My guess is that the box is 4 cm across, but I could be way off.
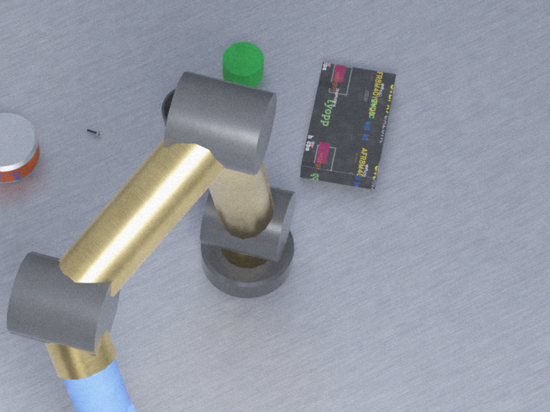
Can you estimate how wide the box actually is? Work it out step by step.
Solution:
Depth ≈ 267.8 cm
Edge pixels: (311, 118), (385, 132)
Size in the image = sqrt((385 - 311)^2 + (132 - 118)^2) = 75 px
Focal length ≈ 2180 px
True size = depth * size in the image / focal length = 267.8 * 75 / 2180 = 9.2 cm
